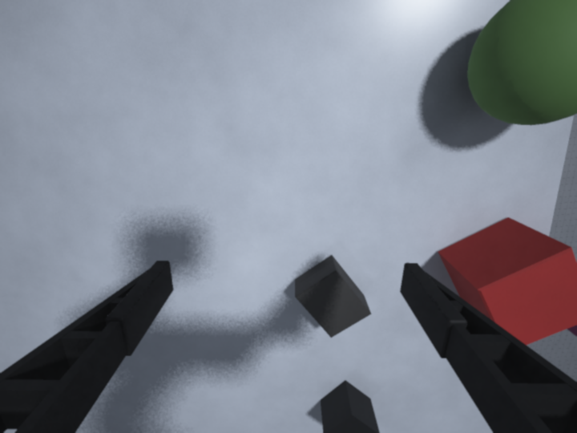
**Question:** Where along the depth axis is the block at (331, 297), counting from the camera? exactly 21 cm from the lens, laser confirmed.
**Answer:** 21 cm

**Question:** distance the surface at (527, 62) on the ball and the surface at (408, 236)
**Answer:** about 12 cm

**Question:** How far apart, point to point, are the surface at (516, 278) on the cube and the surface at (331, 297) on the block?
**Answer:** about 11 cm

